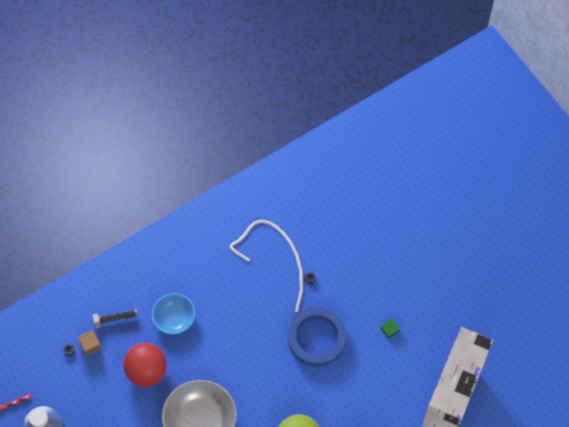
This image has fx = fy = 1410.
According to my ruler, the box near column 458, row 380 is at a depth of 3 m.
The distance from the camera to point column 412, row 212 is 3.43 m.
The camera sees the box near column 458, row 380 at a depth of 3 m.
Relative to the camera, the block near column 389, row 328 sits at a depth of 3.29 m.
